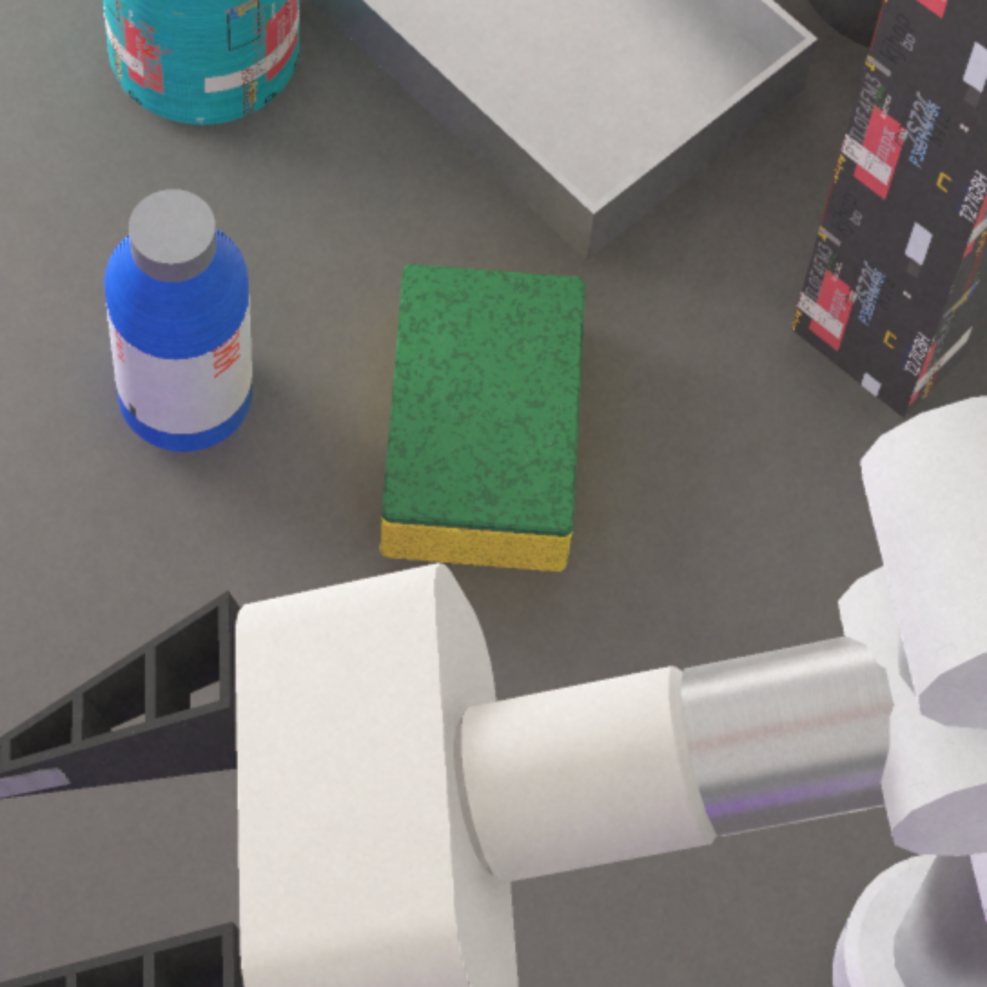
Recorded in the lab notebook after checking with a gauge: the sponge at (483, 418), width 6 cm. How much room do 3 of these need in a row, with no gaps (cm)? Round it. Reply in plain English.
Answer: That would be 18 cm.
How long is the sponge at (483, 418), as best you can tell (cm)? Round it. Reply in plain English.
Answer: The longest visible dimension of the sponge at (483, 418) is 10 cm.
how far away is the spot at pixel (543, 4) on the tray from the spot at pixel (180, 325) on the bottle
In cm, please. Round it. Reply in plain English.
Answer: The segment joining the spot at pixel (180, 325) on the bottle and the spot at pixel (543, 4) on the tray has a length of 23 cm.
